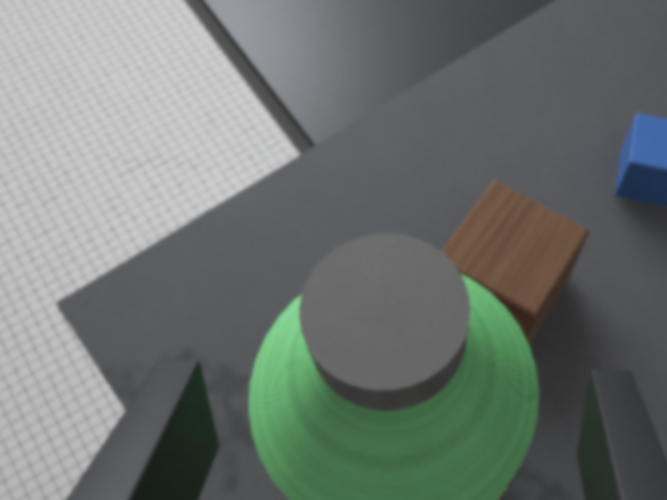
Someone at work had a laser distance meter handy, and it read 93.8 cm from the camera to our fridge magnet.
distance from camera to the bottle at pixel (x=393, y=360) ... 11.9 cm
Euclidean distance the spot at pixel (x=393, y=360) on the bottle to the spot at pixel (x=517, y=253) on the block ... 14.5 cm
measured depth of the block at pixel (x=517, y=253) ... 25.1 cm
